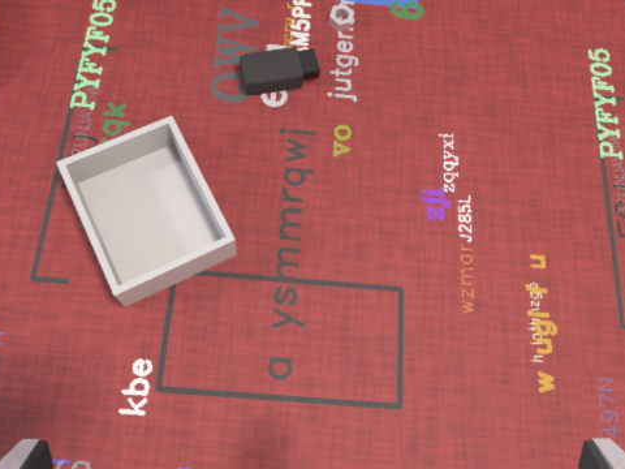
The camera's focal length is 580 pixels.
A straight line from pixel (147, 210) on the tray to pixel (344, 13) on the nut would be 20.4 cm long.
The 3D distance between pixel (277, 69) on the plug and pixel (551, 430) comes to 28.3 cm.
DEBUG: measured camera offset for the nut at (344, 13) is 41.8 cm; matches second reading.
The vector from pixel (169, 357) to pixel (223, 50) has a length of 21.1 cm.
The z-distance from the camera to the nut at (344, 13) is 41.8 cm.
